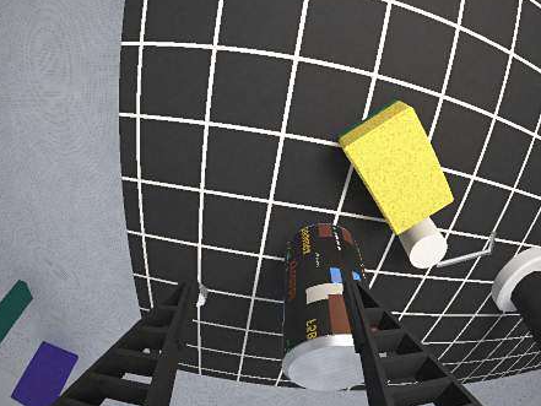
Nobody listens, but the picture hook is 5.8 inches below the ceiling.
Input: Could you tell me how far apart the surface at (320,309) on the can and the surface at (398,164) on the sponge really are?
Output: 4.3 inches
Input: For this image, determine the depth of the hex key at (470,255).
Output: 10.3 inches
